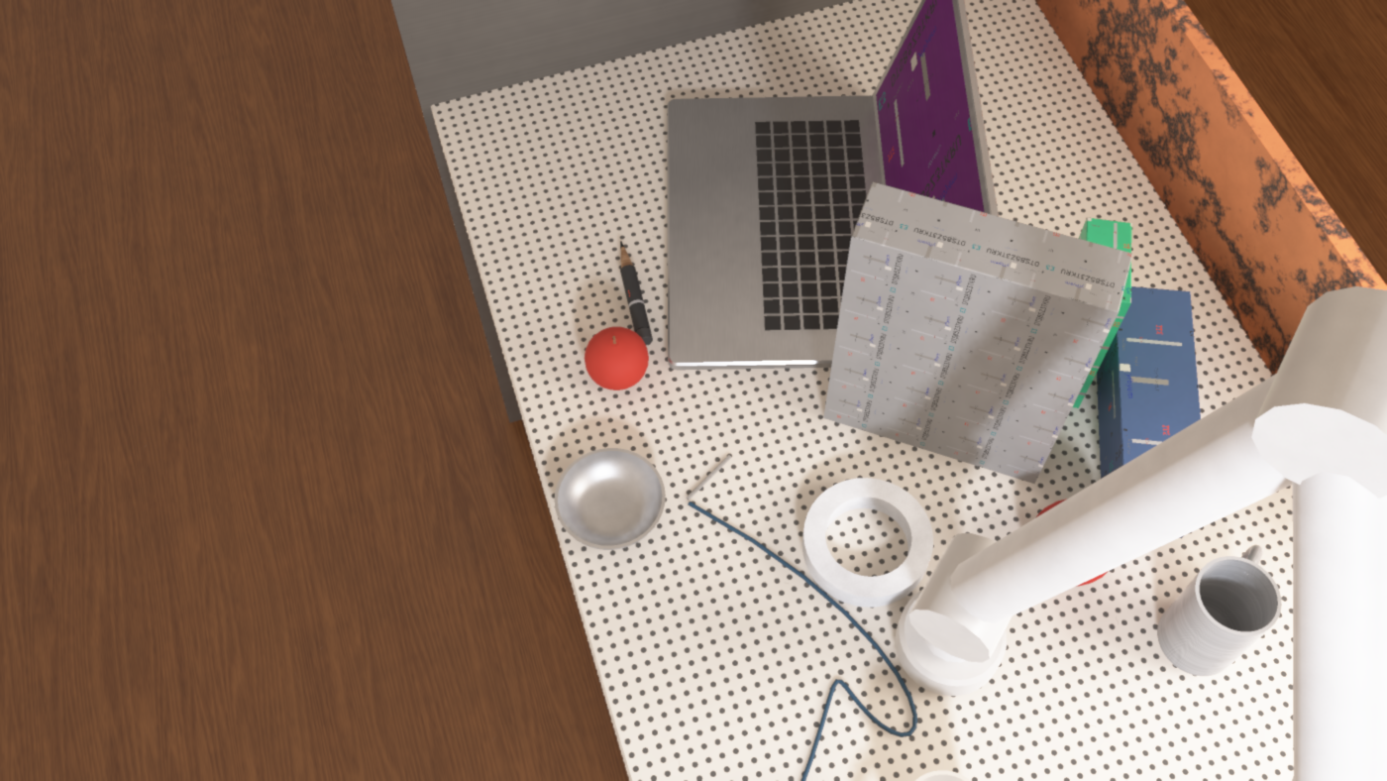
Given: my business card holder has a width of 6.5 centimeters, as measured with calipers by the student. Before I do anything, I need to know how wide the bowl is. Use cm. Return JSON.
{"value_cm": 9.5}
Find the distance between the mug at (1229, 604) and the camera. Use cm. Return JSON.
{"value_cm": 111.4}
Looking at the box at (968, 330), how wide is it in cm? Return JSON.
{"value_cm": 20.1}
